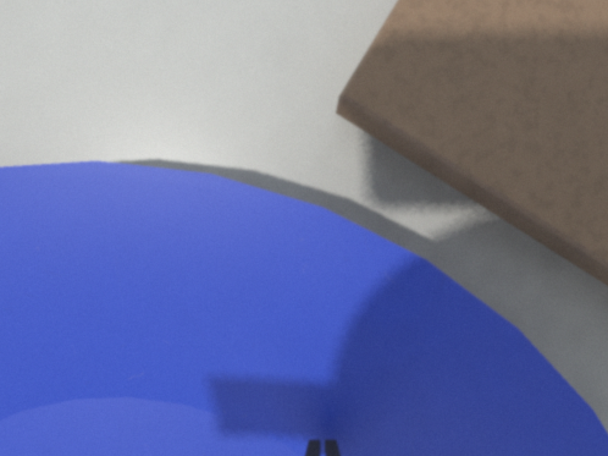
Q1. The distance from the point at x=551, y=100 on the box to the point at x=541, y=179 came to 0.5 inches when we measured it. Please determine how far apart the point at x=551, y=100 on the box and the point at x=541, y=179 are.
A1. 0.5 inches

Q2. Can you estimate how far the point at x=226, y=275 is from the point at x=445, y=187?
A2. 2 inches

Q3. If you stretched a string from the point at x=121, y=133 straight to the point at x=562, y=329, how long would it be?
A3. 4.2 inches

